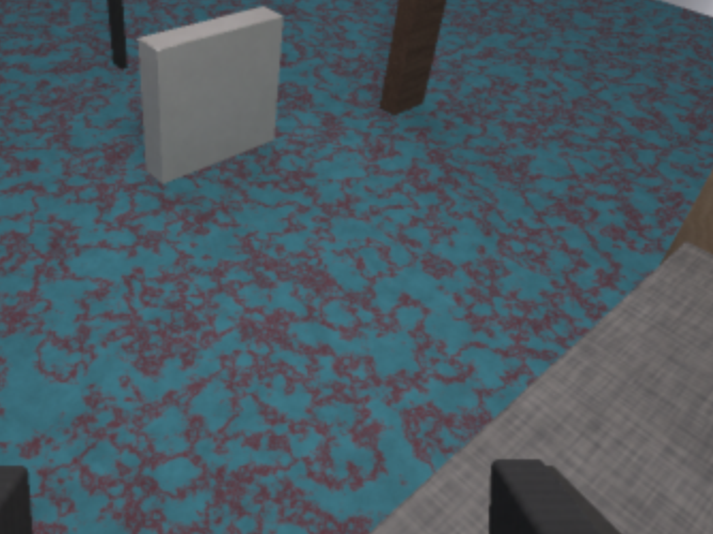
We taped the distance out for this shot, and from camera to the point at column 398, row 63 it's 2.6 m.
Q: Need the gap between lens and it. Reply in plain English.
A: The z-distance from the camera to the point at column 398, row 63 is 2.6 m.
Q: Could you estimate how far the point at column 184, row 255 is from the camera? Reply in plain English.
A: The point at column 184, row 255 is at a depth of 1.93 m.
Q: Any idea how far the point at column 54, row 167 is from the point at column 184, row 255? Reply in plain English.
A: As the crow flies, the point at column 54, row 167 to the point at column 184, row 255 is 0.64 m.
